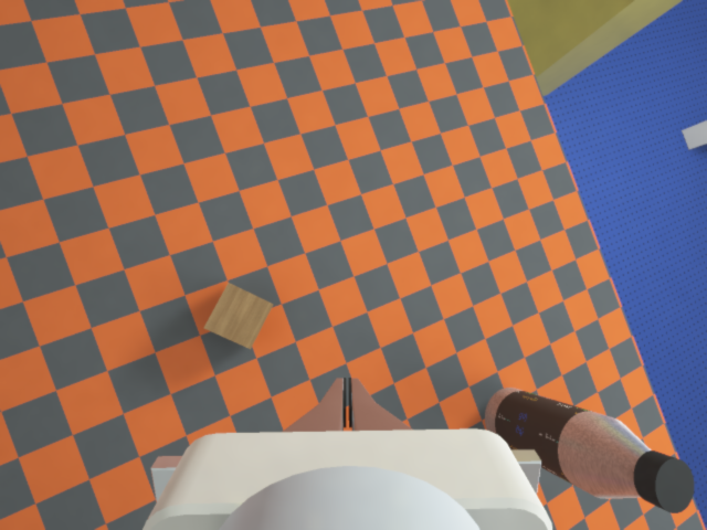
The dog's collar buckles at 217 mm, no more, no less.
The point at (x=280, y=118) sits 333 mm from the camera.
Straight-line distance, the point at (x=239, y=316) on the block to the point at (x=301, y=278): 67 mm.
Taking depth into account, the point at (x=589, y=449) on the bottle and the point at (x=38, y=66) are 472 mm apart.
